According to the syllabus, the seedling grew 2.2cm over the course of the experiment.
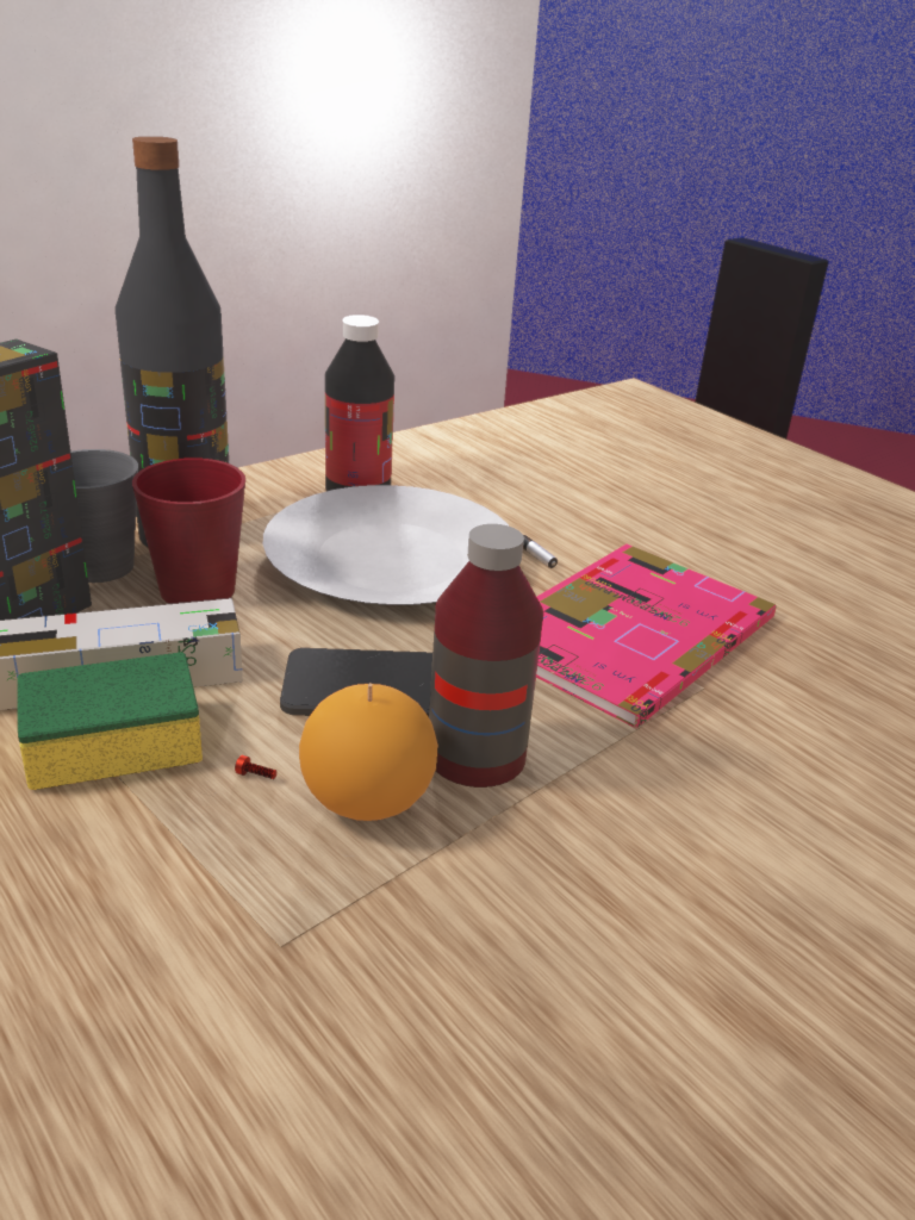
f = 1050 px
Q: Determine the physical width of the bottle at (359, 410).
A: Approx. 5.8cm.
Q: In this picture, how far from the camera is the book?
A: Approx. 76.4cm.
